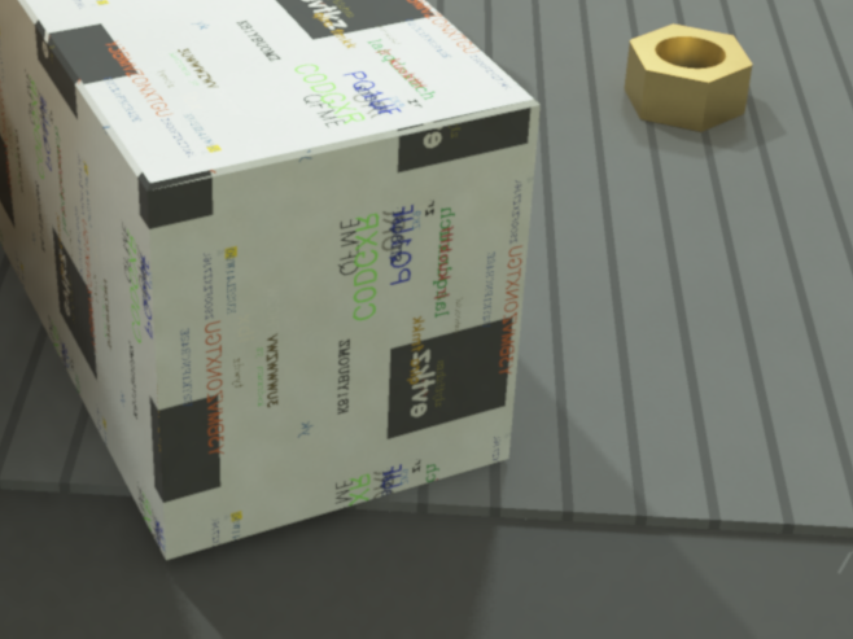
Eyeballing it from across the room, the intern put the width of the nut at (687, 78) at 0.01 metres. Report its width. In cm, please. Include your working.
Depth ≈ 42.0 cm
Edges: (626, 68), (748, 88)
Size in the image = sqrt((748 - 626)^2 + (88 - 68)^2) = 124 px
Focal length ≈ 1770 px
True size = depth * size in the image / focal length = 42.0 * 124 / 1770 = 2.9 cm
